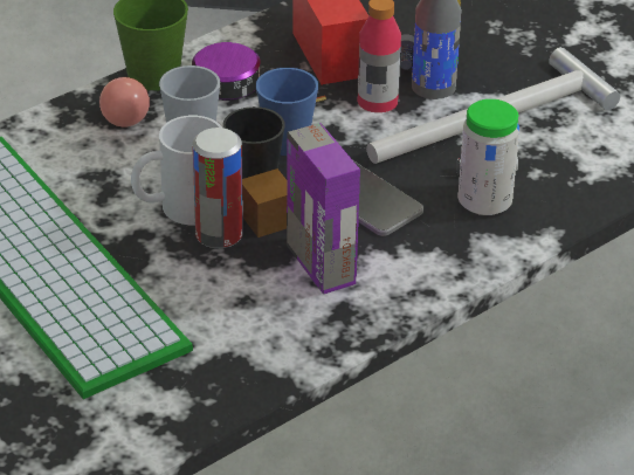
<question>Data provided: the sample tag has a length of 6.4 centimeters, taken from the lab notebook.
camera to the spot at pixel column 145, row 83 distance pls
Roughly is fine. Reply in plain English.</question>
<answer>231 centimeters, roughly.</answer>
